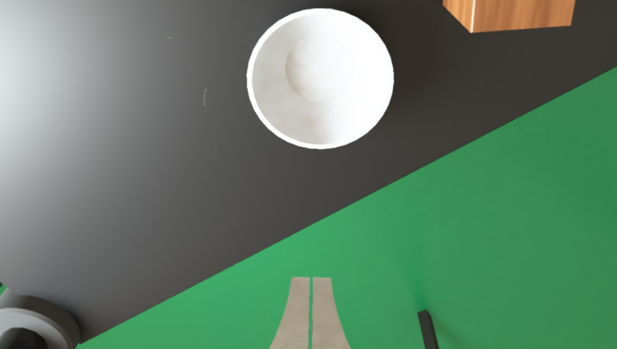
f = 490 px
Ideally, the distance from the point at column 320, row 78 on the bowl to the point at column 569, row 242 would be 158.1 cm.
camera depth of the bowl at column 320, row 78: 35.3 cm
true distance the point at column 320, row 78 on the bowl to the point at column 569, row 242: 153.9 cm
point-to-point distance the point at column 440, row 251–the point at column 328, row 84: 138.9 cm
